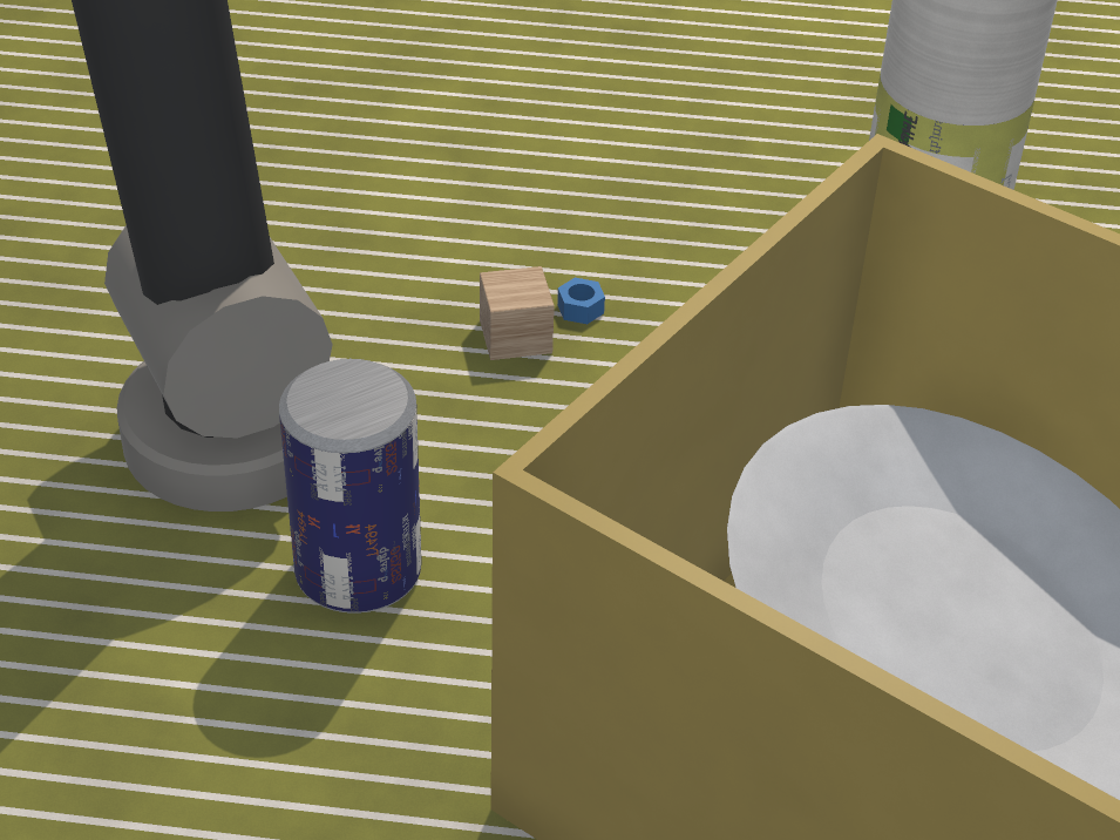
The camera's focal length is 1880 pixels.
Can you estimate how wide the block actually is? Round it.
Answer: 4 cm
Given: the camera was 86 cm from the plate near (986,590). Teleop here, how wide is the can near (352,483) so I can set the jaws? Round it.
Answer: 6 cm
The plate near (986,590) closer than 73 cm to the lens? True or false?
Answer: false
